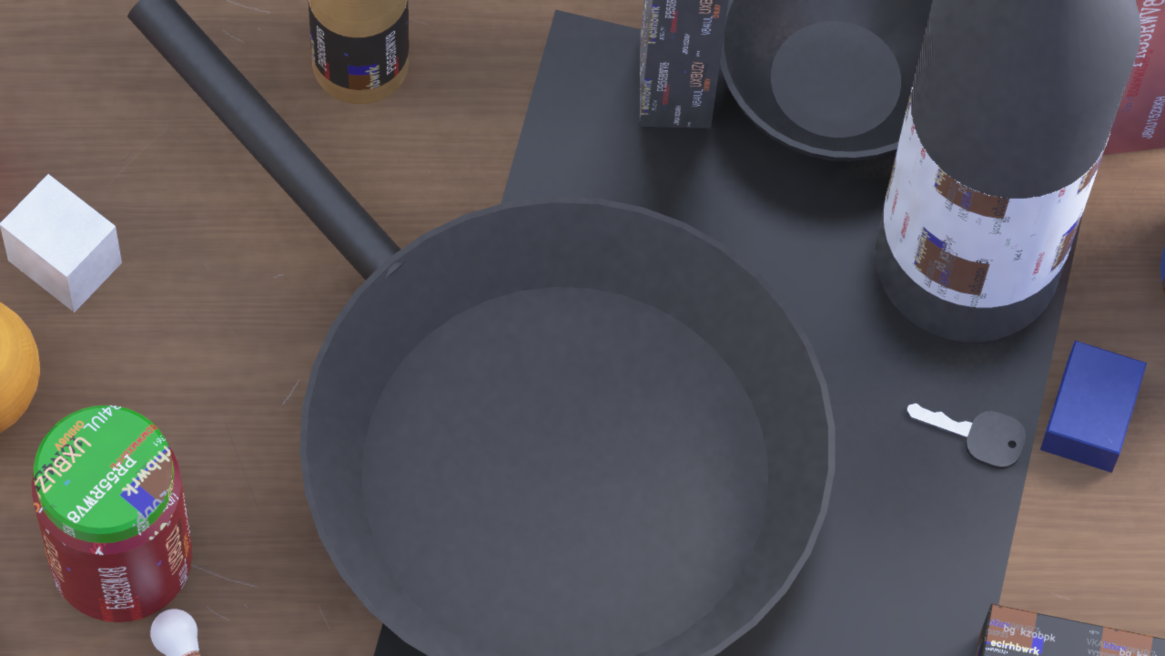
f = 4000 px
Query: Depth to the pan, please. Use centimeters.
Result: 184 centimetres
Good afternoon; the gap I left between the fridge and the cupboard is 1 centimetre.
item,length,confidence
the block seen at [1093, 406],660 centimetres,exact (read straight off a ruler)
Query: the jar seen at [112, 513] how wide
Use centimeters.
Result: 6 centimetres
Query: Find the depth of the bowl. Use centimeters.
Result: 191 centimetres
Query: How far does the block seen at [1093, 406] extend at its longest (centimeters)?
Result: Roughly 5 centimetres. The 660 centimetres figure must have the wrong number or unit.
